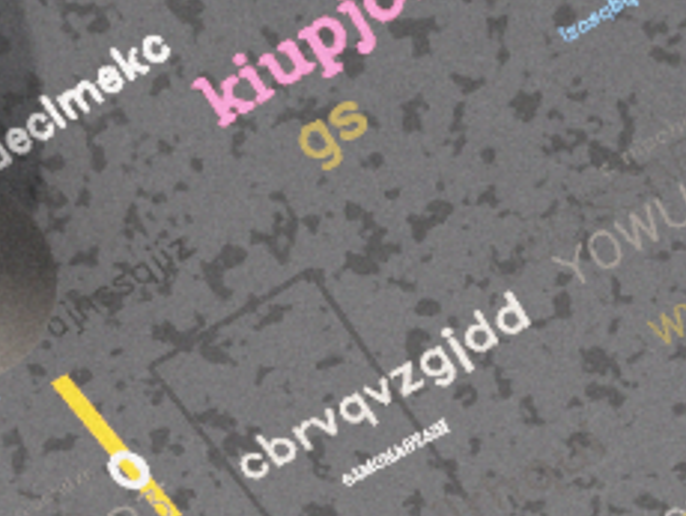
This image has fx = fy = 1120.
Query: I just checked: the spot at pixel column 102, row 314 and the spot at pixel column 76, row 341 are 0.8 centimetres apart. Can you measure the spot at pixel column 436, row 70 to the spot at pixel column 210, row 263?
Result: 5.5 centimetres
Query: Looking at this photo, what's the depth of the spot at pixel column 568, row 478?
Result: The camera is 23.1 centimetres from the spot at pixel column 568, row 478.
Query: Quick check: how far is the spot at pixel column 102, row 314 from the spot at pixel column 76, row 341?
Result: From what you told me, 0.8 centimetres.
